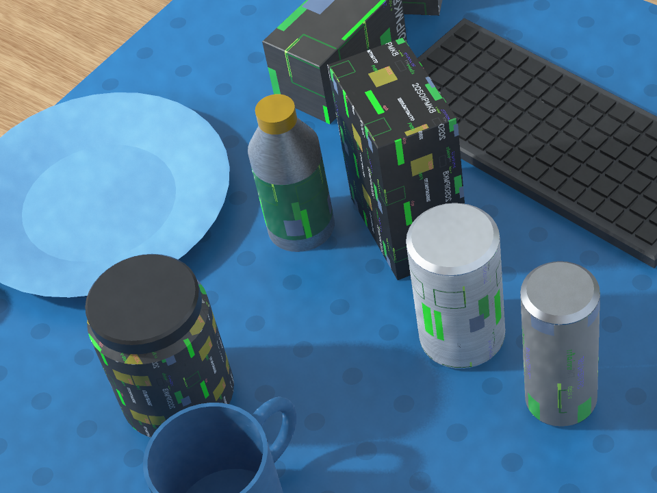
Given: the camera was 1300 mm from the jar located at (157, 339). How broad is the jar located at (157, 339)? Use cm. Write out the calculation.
Distance from the camera = 130.0 cm (your figure)
Opposite edges: (101, 363), (213, 315)
Span in the image = √((213 - 101)² + (363 - 315)²) = 122 px
Focal length ≈ 1430 px
Physical span = distance from the camera · span in the image / focal length = 130.0 · 122 / 1430 = 11.1 cm
